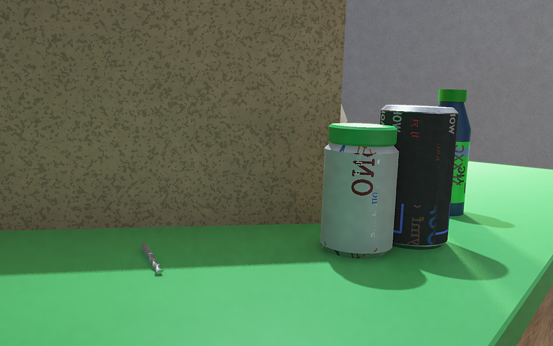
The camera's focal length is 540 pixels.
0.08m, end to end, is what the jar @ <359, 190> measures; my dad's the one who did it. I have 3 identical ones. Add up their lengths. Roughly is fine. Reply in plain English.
Going by the figure you gave, it's 0.24m.
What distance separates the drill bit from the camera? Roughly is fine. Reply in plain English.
In camera coordinates, the drill bit has a depth of 0.3m.
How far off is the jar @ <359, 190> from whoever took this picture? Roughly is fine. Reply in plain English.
The camera depth at the jar @ <359, 190> is 0.31m.
